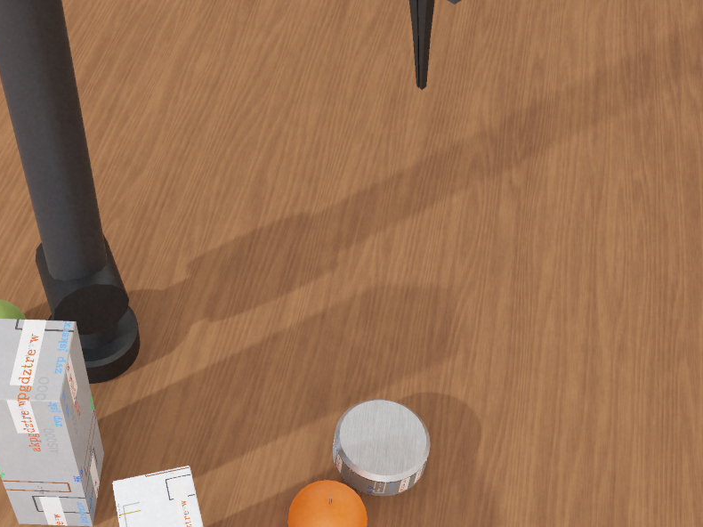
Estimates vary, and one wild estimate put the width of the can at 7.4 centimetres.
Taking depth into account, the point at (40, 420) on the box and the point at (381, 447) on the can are 30.7 centimetres apart.
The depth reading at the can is 87.8 centimetres.
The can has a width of 8.2 centimetres.
